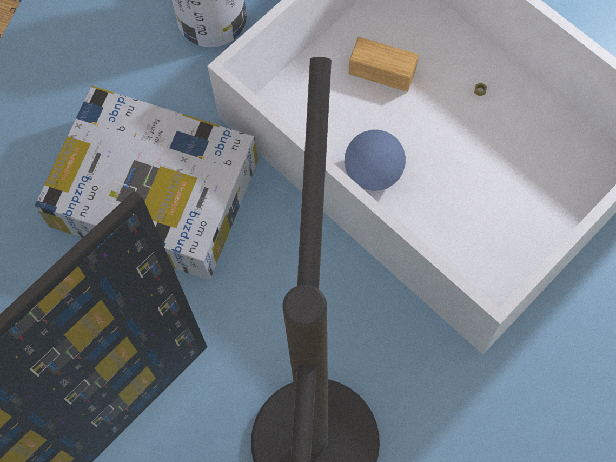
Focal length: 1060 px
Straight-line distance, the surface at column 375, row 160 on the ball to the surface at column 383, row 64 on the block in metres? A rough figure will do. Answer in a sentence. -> Going straight from the surface at column 375, row 160 on the ball to the surface at column 383, row 64 on the block covers 0.14m.
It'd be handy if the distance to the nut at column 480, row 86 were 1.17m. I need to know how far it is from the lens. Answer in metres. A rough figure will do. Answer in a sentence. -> In camera coordinates, the nut at column 480, row 86 has a depth of 1.22m.
